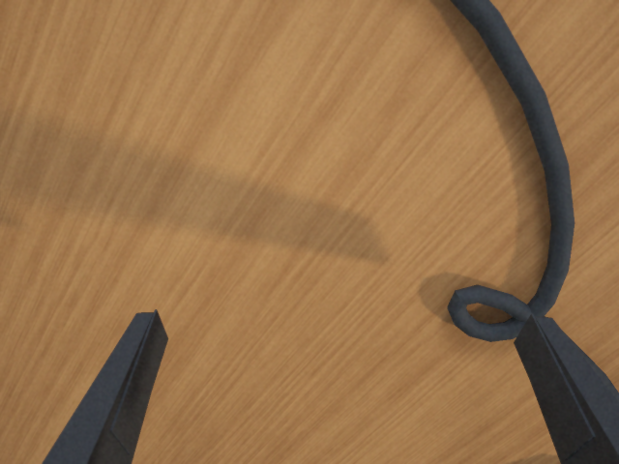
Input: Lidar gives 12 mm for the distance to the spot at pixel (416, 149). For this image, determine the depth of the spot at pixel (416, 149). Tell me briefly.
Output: It looks closer to 12.4 cm, so I'd double-check that 12 mm.
